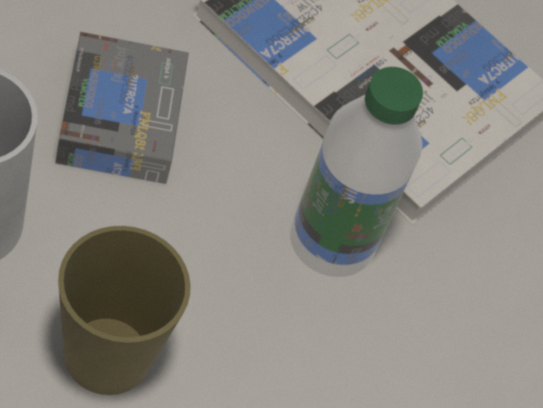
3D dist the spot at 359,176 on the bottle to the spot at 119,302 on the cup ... 15.9 centimetres.
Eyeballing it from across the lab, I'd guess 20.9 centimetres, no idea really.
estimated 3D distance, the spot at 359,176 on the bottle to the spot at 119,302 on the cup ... 15.9 centimetres.
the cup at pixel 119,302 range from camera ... 102.5 centimetres.
